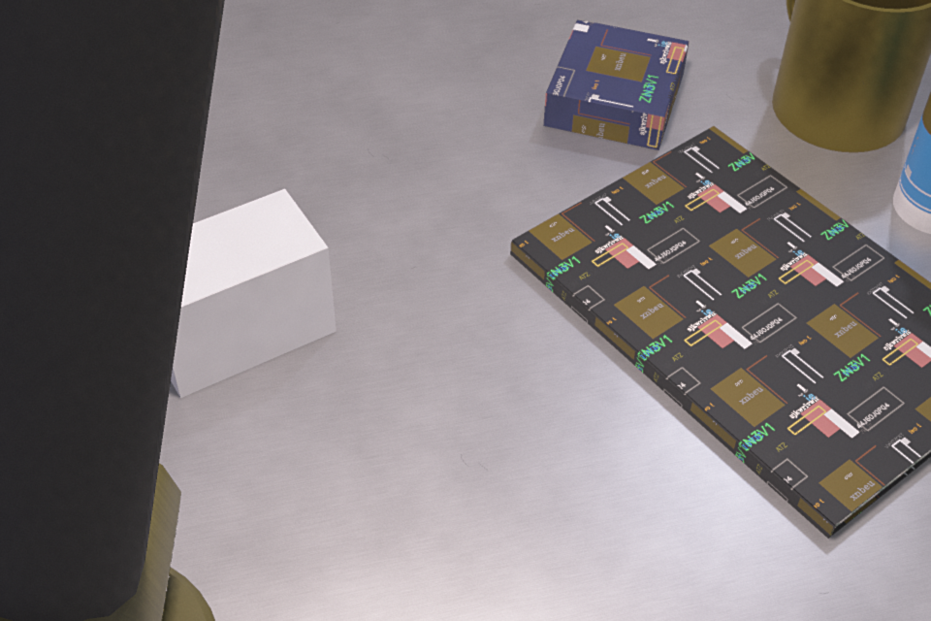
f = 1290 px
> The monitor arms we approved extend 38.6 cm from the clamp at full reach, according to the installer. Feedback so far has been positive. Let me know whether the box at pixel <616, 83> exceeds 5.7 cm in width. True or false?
true
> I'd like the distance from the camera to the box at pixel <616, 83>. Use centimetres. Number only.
82
